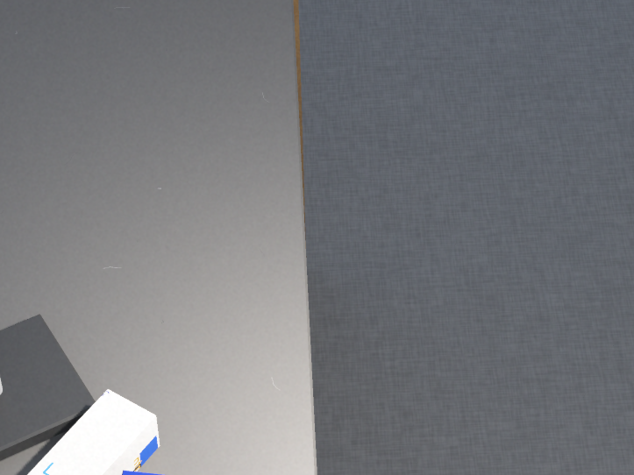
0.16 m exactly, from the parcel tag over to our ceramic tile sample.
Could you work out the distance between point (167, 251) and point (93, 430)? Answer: 0.2 m
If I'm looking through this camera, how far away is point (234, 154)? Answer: 1.7 m
